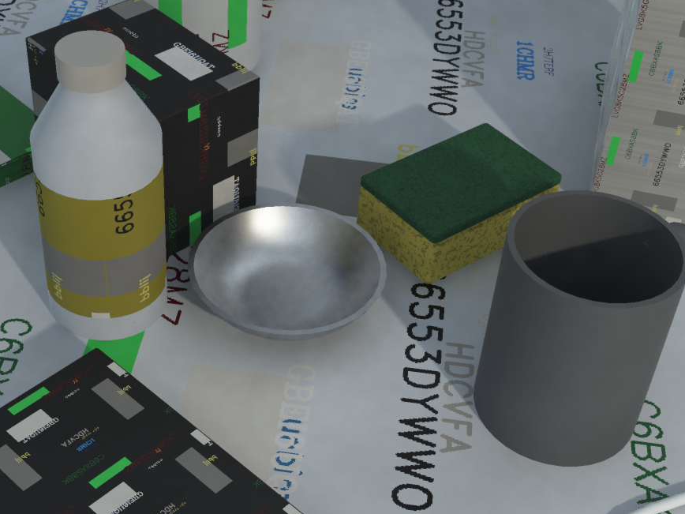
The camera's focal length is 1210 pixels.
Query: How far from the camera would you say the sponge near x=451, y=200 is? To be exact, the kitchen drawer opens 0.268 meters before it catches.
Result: around 0.639 meters
